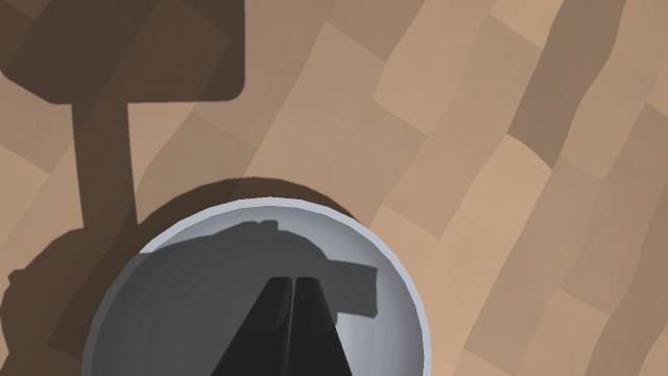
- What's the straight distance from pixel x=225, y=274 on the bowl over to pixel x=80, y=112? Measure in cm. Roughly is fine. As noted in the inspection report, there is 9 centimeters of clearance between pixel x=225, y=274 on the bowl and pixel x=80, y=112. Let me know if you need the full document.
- 9 centimeters
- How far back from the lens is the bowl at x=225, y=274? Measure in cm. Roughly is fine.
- 19 centimeters
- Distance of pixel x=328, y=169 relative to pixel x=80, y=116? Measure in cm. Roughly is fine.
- 11 centimeters
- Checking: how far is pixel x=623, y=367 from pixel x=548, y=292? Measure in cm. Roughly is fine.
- 6 centimeters
